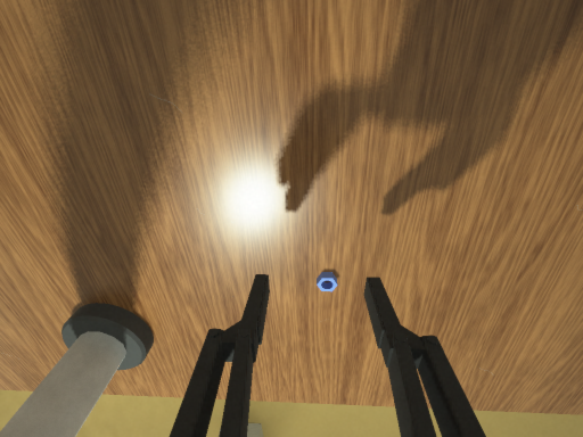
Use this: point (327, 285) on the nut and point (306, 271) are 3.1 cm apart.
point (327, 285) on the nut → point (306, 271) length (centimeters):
3.1
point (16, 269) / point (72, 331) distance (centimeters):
10.9
